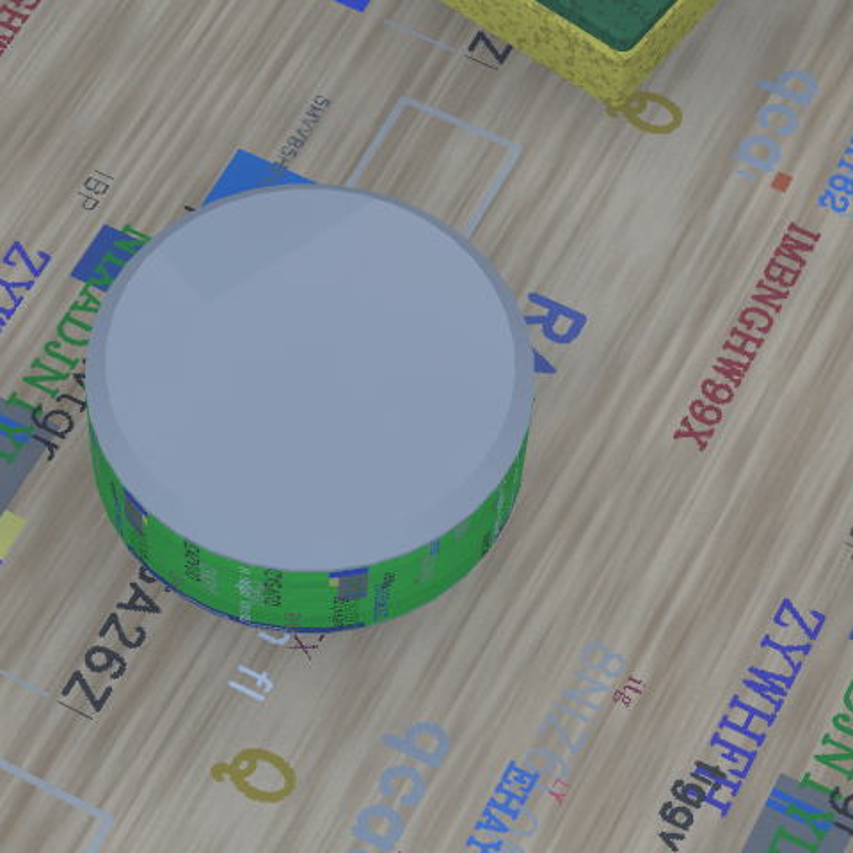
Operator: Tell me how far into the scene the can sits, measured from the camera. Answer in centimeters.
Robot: The can sits about 57.2 centimetres away.
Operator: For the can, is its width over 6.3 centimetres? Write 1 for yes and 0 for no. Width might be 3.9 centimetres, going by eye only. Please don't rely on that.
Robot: 1
